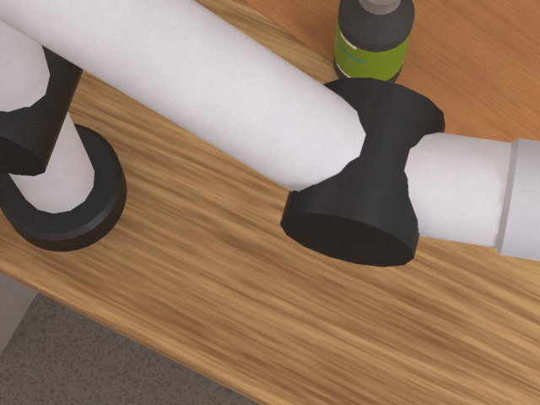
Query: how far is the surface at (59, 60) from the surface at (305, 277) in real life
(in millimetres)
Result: 251 millimeters
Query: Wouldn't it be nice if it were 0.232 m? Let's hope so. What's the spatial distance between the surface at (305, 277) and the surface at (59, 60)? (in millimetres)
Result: 251 millimeters
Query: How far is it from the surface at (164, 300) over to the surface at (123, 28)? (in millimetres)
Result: 329 millimeters
